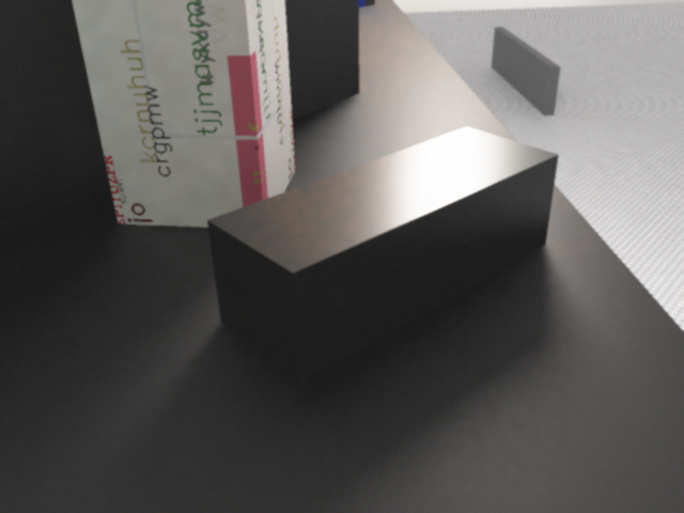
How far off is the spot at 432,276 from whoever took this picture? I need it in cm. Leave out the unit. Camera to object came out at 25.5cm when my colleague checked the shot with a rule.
25.5

